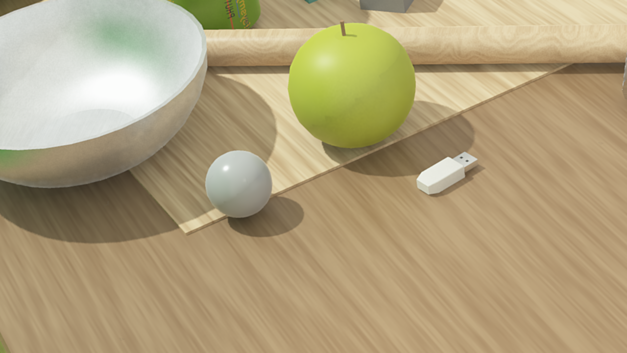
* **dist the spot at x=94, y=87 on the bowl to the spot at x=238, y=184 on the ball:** 0.199 metres
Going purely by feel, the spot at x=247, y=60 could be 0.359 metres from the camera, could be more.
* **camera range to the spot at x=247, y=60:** 1.183 metres
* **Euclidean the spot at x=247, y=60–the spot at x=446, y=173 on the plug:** 0.197 metres
